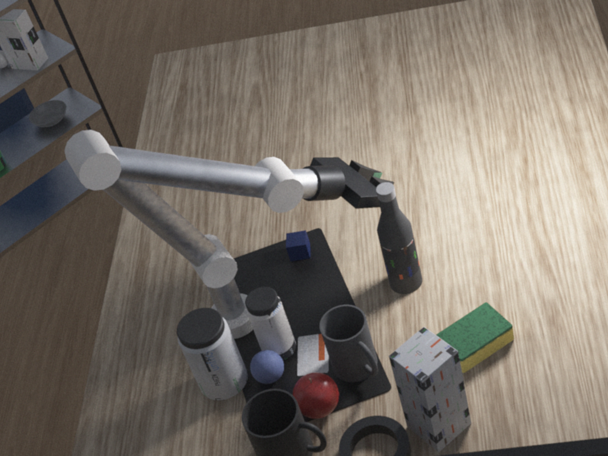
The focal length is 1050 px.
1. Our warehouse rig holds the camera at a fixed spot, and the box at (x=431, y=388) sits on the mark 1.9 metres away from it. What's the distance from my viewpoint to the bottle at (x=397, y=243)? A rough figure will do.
~2.2 metres
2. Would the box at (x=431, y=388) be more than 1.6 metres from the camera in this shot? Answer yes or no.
Yes
